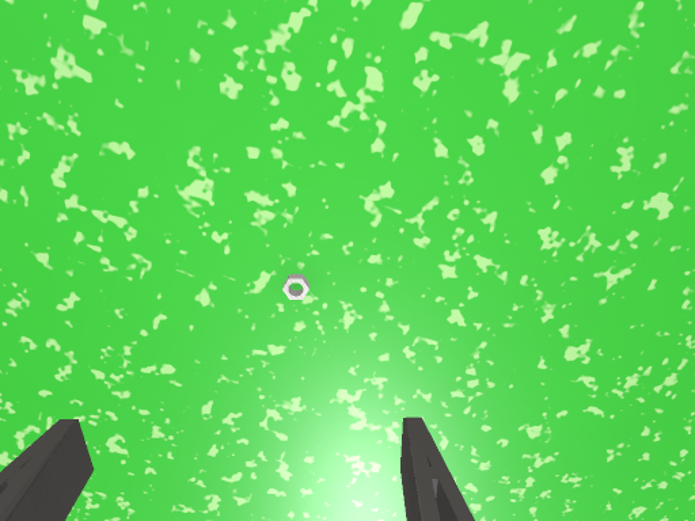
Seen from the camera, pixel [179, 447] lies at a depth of 0.242 m.
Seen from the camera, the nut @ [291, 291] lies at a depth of 0.205 m.
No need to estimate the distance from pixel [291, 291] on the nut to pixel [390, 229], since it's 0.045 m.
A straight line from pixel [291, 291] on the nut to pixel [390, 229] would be 0.045 m long.
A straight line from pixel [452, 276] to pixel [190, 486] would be 0.161 m long.
